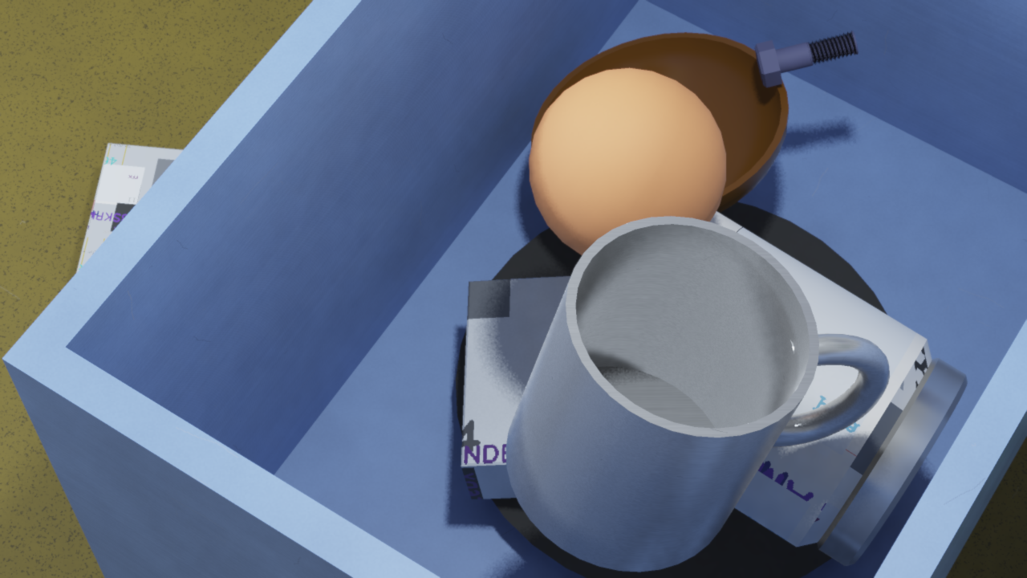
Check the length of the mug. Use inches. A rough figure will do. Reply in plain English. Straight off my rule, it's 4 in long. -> The true length of the mug, not its pixel size, is 4 in.
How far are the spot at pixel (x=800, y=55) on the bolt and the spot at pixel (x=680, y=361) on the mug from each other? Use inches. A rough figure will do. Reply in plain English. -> Straight-line distance, the spot at pixel (x=800, y=55) on the bolt to the spot at pixel (x=680, y=361) on the mug: 6 in.
